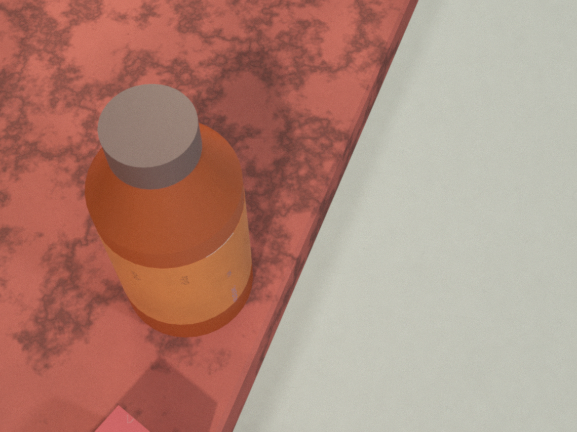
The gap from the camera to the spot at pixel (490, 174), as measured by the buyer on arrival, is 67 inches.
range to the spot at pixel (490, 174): 67 inches
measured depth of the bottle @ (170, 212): 13.3 inches
